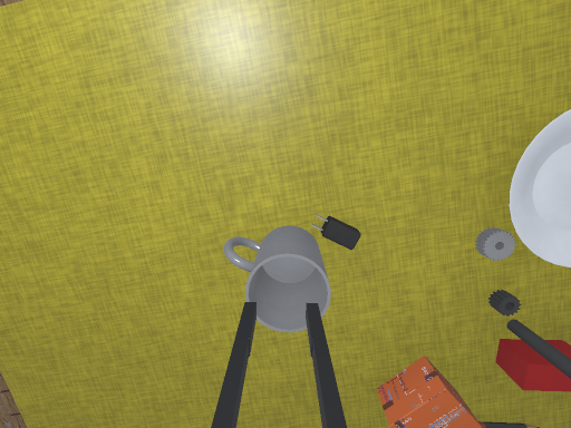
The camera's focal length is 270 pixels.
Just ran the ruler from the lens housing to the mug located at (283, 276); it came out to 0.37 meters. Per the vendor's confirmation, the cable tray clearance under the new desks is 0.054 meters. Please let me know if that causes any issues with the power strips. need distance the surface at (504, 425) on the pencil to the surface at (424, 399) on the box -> ~0.182 meters.
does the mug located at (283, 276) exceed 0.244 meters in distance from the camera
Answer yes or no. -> Yes.
